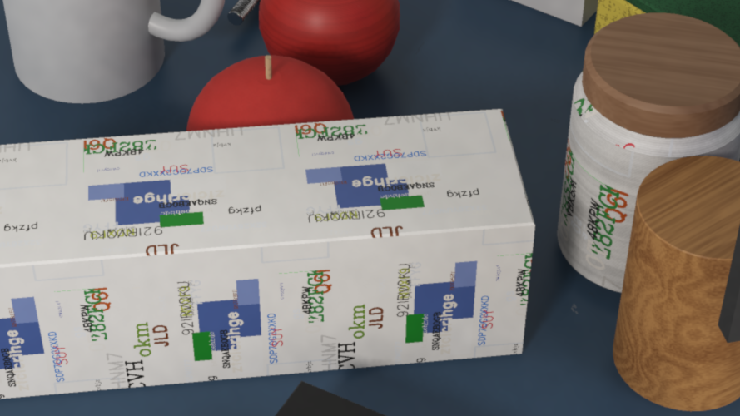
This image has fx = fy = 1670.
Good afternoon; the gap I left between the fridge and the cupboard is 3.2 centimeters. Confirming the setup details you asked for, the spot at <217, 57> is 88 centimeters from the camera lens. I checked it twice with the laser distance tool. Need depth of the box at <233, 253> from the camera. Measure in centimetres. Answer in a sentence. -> The camera is separated from the box at <233, 253> by 66.4 centimeters.
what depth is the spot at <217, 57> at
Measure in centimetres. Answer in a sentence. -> Along the camera's viewing axis, the spot at <217, 57> is 88 centimeters out.
